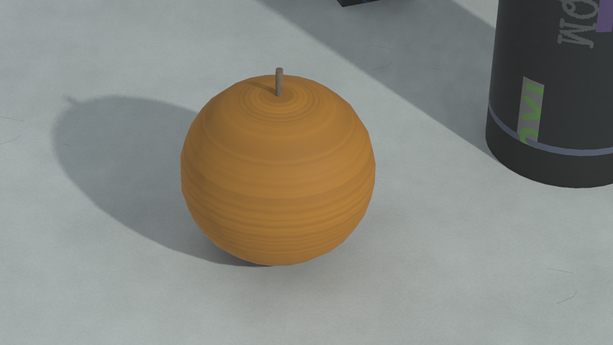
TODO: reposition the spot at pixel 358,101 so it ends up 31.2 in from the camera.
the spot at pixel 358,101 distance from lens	26.9 in.
